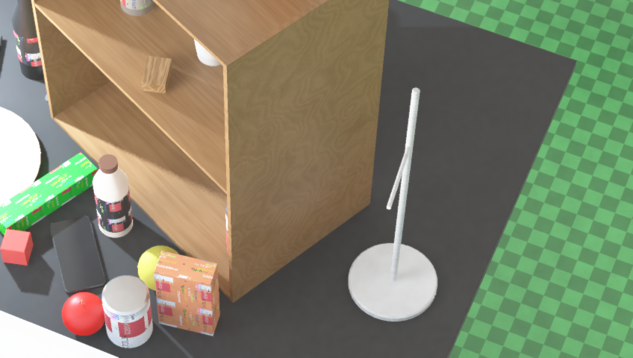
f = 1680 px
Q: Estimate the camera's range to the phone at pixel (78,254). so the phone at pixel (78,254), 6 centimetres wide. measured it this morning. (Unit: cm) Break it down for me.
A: Physical size = 6.0 cm, as given
Opposite edges: (57, 259), (97, 249)
Size in the image = √((97 − 57)² + (259 − 249)²) = 41 px
Depth = focal length × physical size ÷ size in the image = 1680 × 6.0 ÷ 41 = 245.9 cm
